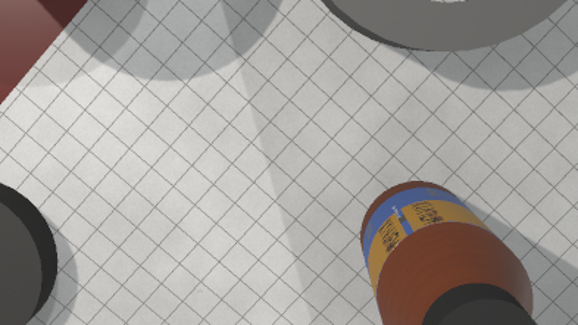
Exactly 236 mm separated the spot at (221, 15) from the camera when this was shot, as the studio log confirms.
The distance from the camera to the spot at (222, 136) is 242 mm.
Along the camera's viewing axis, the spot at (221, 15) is 236 mm out.
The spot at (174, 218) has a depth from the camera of 247 mm.
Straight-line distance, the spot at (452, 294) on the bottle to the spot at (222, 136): 109 mm.
